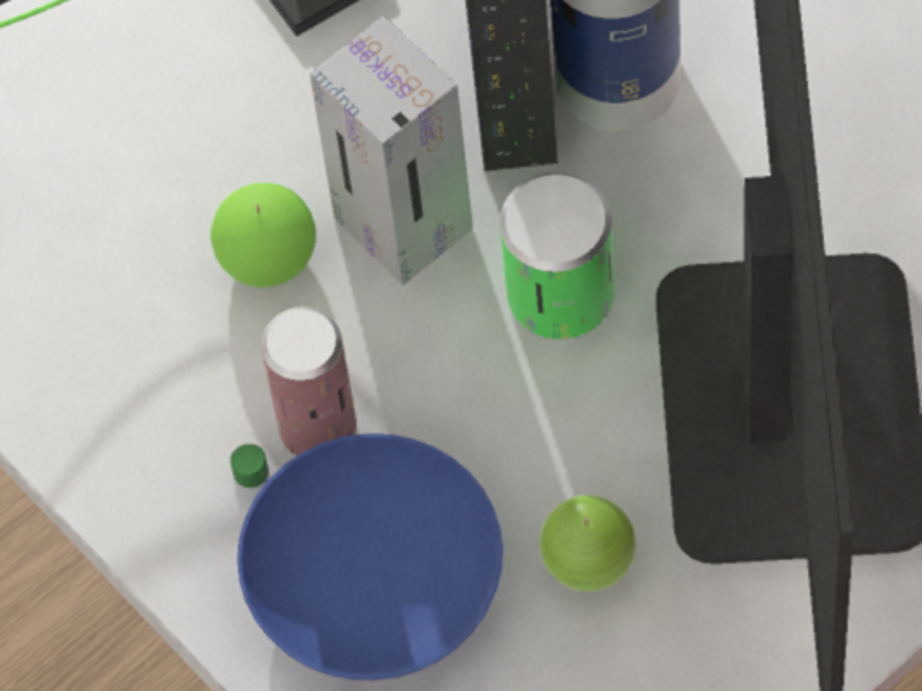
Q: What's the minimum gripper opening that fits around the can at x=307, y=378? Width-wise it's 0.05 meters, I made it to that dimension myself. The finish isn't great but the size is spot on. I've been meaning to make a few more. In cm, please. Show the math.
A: Real size: about 5.0 cm (from the question)
Answer: 5.0 cm
